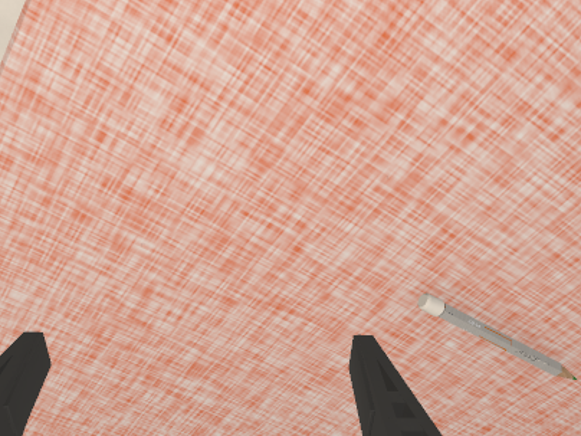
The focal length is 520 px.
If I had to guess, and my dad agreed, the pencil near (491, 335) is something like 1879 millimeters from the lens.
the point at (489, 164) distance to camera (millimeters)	198
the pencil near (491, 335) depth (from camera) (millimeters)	239
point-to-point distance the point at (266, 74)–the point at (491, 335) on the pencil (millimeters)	153
